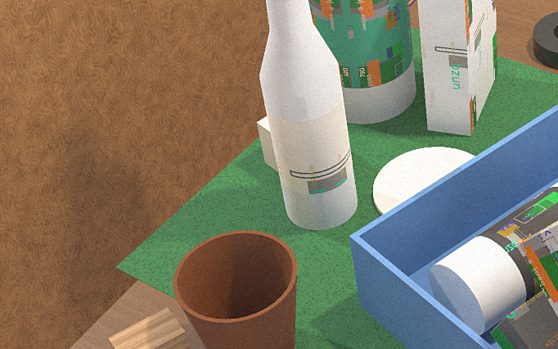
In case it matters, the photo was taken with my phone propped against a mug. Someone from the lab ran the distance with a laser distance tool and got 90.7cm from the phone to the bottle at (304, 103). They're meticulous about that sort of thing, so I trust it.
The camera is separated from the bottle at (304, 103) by 90.7cm.
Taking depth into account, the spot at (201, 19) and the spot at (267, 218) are 49.2cm apart.
